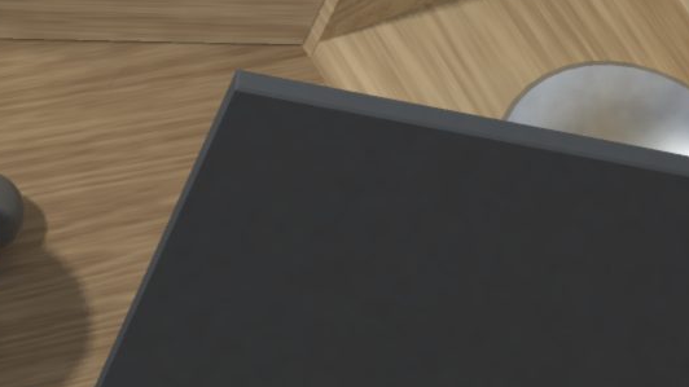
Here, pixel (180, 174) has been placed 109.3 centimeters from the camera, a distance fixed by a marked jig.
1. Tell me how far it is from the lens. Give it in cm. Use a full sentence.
Relative to the camera, pixel (180, 174) sits at a depth of 109.3 centimeters.
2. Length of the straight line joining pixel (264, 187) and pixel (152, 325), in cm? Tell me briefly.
Straight-line distance, pixel (264, 187) to pixel (152, 325): 8.9 centimeters.
